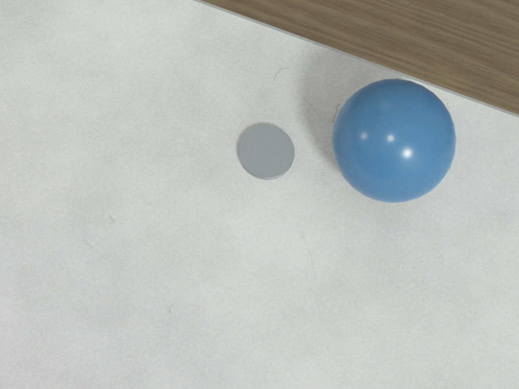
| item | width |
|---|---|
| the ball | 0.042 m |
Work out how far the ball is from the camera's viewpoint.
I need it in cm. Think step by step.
True size ≈ 4.2 cm, as given
Endpoints: (342, 106), (445, 174)
Size in pixels = √((445 − 342)² + (174 − 106)²) = 123 px
Focal length ≈ 1540 px
Distance = focal length × true size / size in pixels = 1540 × 4.2 / 123 = 52.6 cm
